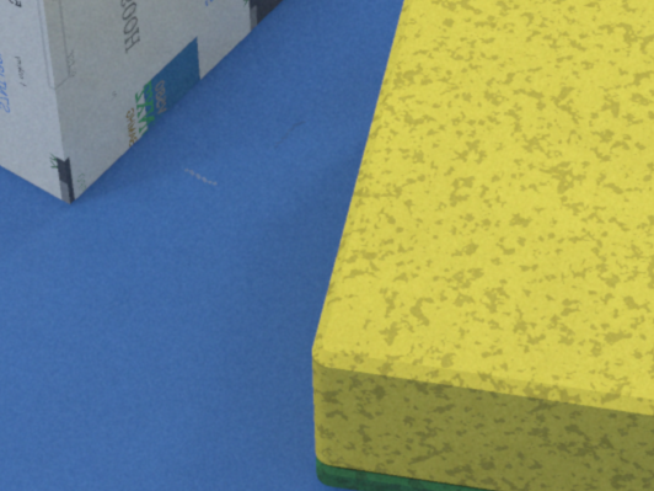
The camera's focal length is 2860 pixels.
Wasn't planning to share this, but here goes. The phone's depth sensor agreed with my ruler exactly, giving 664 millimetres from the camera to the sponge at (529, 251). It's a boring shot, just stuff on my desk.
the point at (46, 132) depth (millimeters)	725
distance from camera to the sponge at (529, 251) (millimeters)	664
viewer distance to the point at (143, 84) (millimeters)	744
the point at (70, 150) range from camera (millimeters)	729
